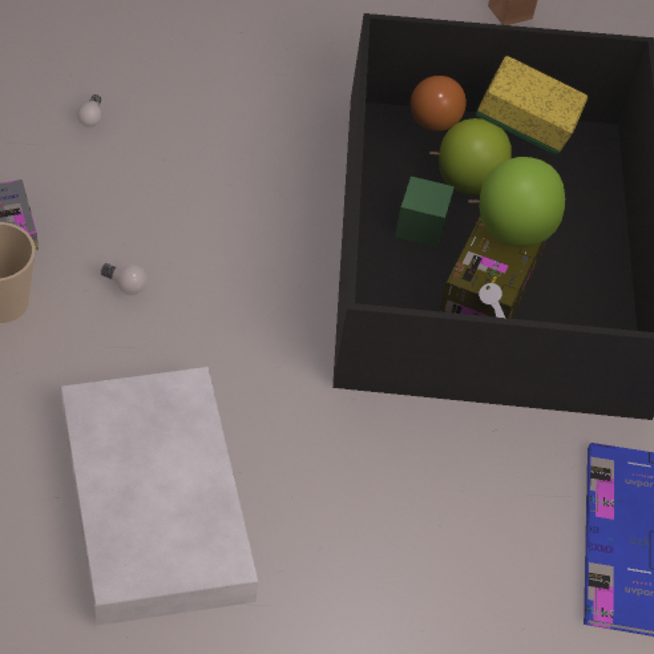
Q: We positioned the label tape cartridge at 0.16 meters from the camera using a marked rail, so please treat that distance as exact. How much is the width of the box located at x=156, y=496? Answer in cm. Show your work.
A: Depth ≈ 126.4 cm
Edges: (79, 506), (234, 482)
Span in pixels = √((234 - 79)² + (506 - 482)²) = 157 px
Focal length ≈ 1450 px
Actual span = depth · span in pixels / focal length = 126.4 · 157 / 1450 = 13.7 cm
